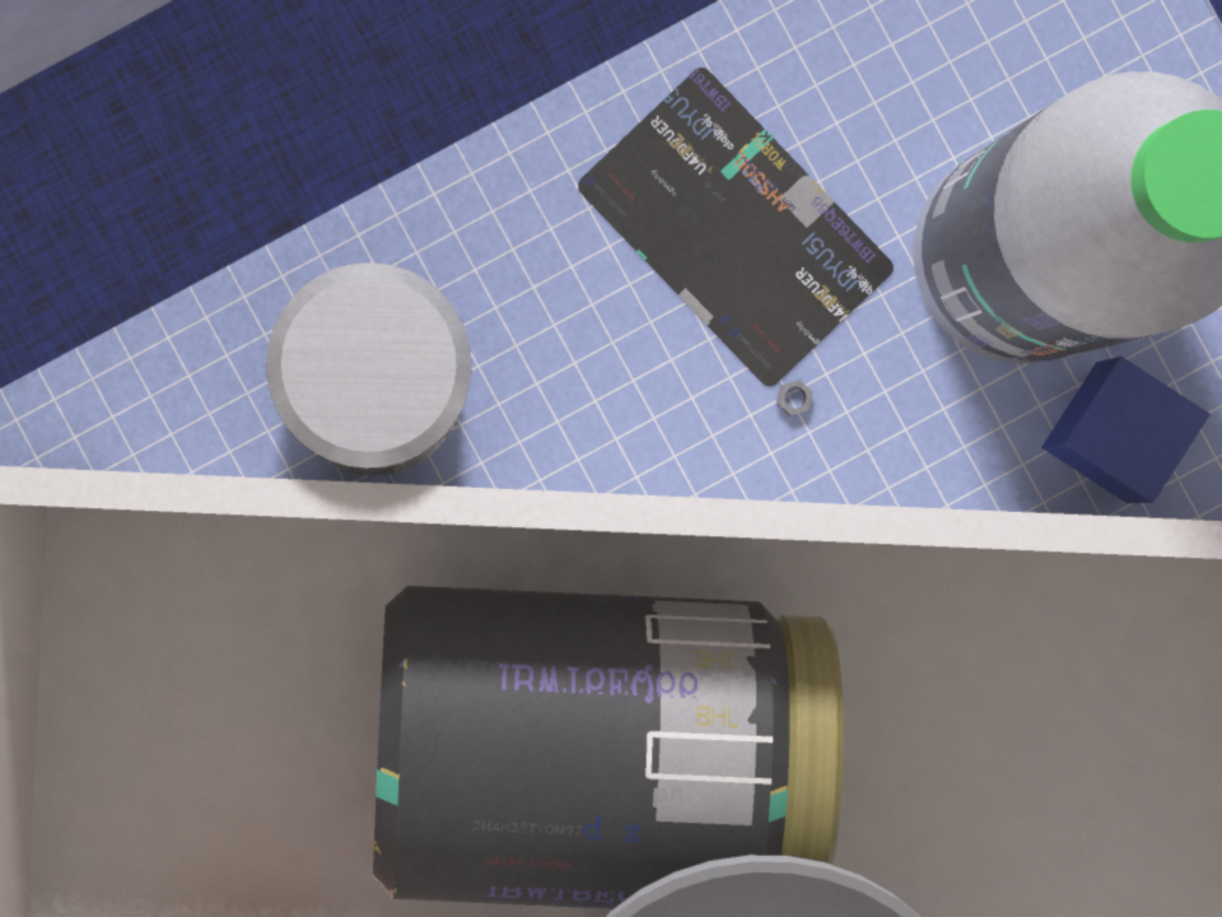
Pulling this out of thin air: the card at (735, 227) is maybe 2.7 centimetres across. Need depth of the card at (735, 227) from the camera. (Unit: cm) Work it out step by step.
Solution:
Physical span ≈ 5.4 cm
Edge pixels: (671, 288), (799, 166)
Span in the image = √((799 - 671)² + (288 - 166)²) = 177 px
Focal length ≈ 2900 px
Depth = focal length × physical span / span in the image = 2900 × 5.4 / 177 = 88.5 cm
